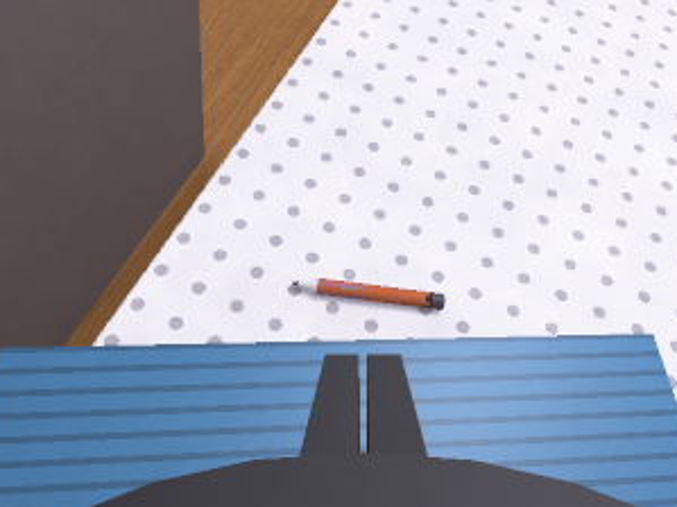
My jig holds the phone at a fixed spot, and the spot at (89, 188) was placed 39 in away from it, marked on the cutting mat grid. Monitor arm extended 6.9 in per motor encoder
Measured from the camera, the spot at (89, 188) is 39 in away.
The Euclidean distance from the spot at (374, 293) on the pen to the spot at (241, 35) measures 49.2 in.
